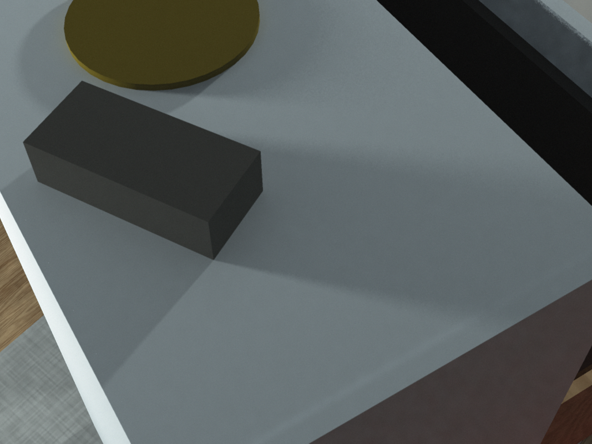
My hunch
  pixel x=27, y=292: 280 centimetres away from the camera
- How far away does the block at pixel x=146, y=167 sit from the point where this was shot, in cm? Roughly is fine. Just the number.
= 35
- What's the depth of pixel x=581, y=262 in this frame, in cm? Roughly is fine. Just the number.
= 35
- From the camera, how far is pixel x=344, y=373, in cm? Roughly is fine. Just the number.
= 33
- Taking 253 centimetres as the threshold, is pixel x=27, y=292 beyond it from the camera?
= no
